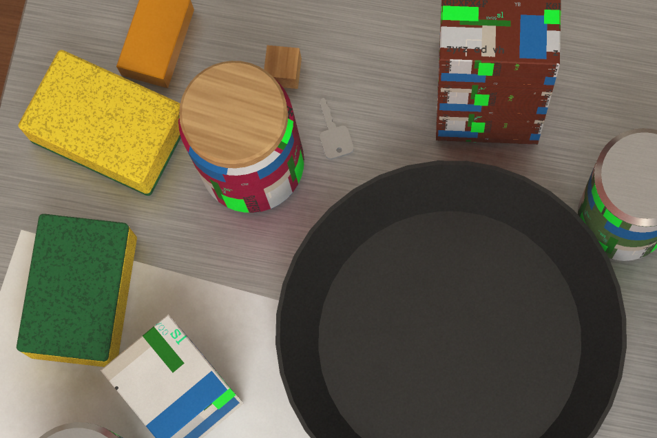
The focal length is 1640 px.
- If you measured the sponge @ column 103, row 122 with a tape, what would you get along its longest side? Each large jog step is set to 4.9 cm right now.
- 10.5 cm
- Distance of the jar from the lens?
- 105.8 cm
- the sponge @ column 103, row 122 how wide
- 6.9 cm
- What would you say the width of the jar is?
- 7.4 cm
